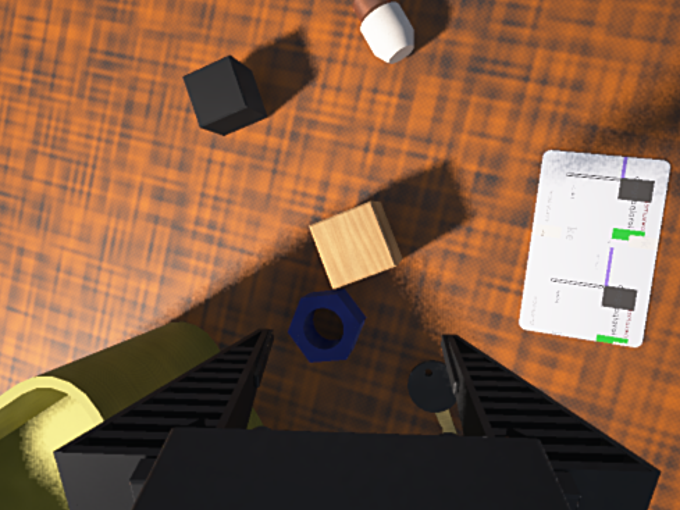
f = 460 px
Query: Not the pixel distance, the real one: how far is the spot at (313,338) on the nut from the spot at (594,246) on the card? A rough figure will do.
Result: ~6 inches
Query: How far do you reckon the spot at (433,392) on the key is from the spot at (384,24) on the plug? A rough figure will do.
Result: ~7 inches
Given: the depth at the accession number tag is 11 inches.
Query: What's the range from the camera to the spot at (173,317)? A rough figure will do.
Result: ~10 inches
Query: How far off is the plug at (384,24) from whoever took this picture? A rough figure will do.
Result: ~8 inches
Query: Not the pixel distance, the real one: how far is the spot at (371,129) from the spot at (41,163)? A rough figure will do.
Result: ~8 inches
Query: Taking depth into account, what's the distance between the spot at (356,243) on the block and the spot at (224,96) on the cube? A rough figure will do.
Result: ~4 inches
